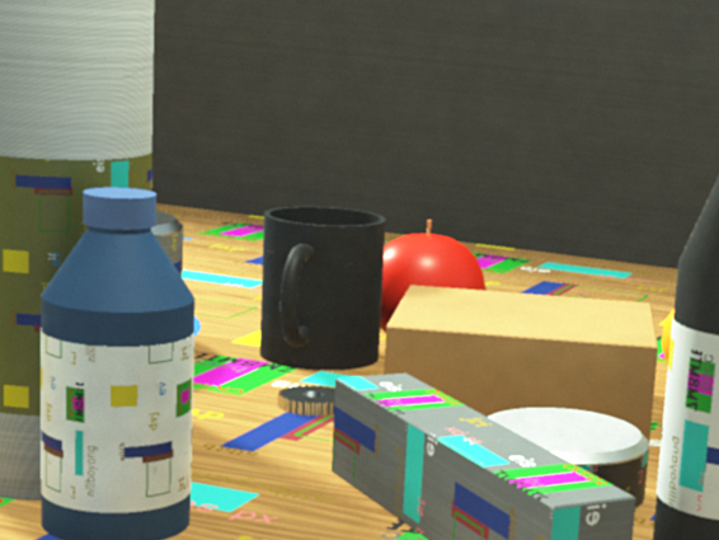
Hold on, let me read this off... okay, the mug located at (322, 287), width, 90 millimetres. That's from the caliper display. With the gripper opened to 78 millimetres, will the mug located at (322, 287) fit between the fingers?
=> no
